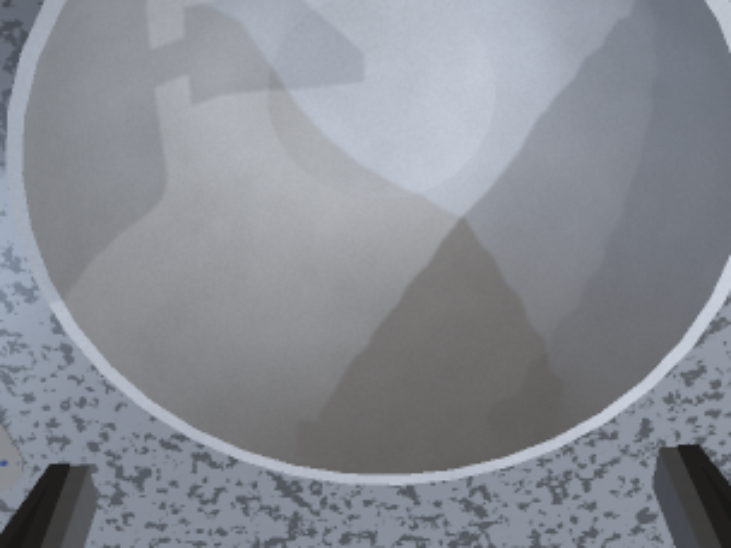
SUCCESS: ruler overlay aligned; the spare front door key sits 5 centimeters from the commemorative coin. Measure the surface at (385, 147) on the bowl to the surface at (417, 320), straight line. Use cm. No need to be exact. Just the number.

4

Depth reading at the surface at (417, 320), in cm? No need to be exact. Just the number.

23

